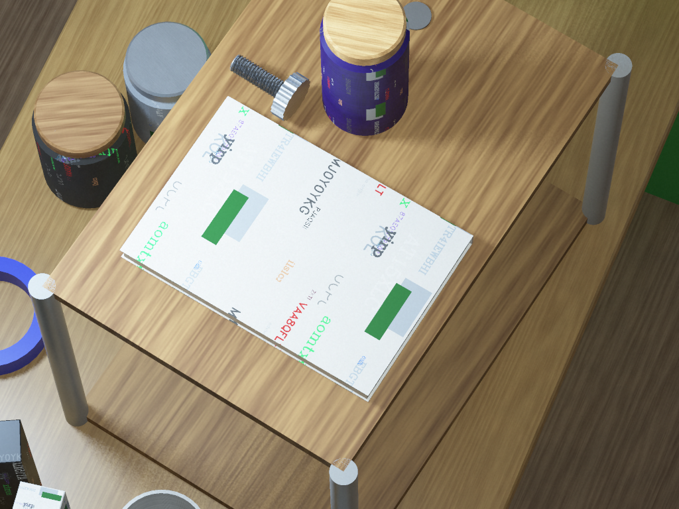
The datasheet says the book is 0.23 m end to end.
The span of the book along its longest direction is 0.23 m.
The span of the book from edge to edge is 0.16 m.
